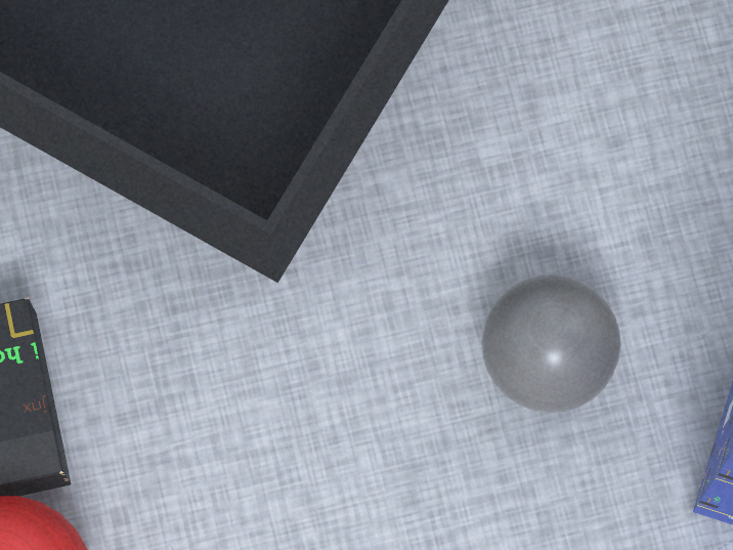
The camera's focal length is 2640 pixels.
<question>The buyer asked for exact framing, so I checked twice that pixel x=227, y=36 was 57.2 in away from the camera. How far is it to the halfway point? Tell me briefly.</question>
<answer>That comes to 28.6 in.</answer>
